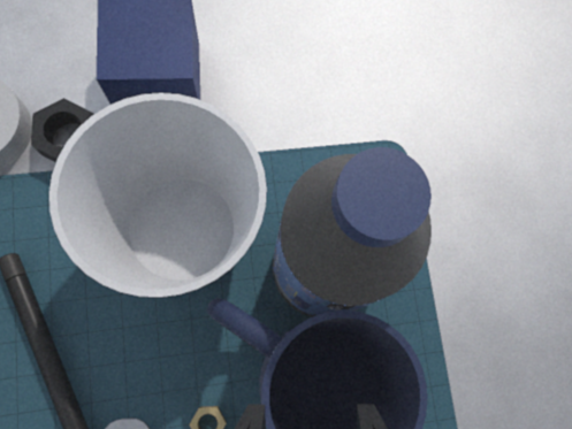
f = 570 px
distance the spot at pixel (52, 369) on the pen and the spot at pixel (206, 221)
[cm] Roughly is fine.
11 cm.

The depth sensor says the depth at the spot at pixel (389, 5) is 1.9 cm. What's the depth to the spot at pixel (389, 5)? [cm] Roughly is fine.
1.9 cm can't be right. It looks like about 37 cm.

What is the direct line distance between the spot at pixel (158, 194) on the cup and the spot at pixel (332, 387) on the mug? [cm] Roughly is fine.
14 cm.

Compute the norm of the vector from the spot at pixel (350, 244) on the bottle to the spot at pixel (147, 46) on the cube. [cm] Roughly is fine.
17 cm.

